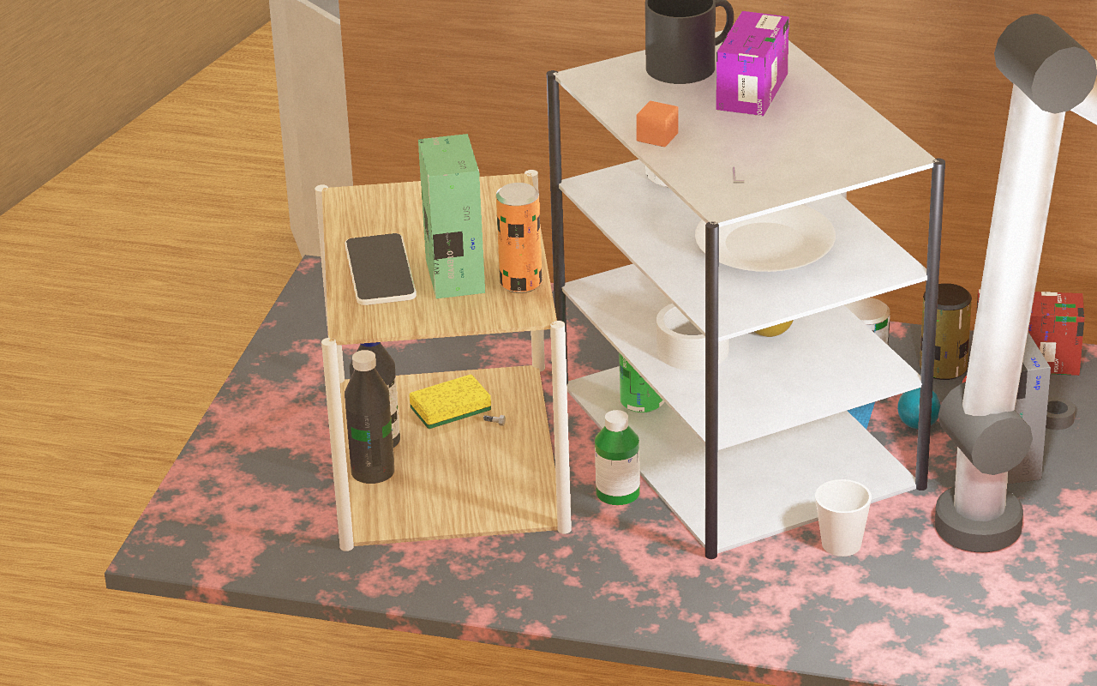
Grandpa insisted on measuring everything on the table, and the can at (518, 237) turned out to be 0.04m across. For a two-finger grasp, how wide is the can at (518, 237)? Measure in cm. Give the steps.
Real span ~ 4.0 cm (from the question)
No estimate is needed, so the answer is 4.0 cm.
